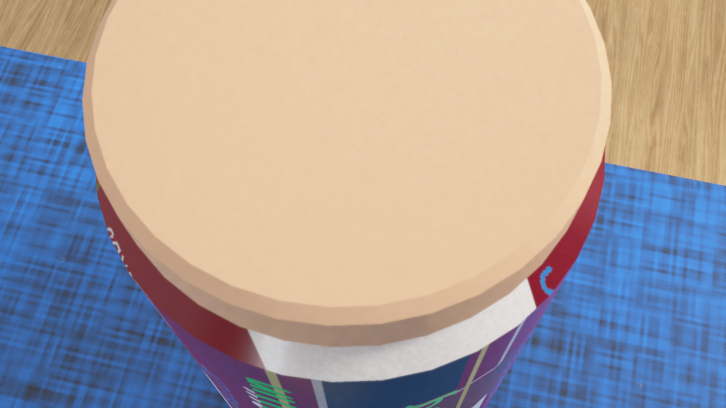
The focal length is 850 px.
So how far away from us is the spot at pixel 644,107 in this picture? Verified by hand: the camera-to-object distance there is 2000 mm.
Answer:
2000 mm
